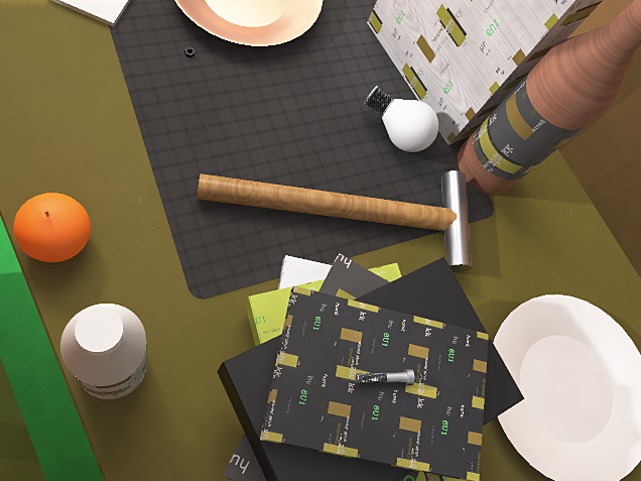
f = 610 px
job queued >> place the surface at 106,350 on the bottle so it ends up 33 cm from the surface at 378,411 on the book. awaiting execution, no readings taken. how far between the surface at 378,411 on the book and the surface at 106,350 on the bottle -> 20.4 cm
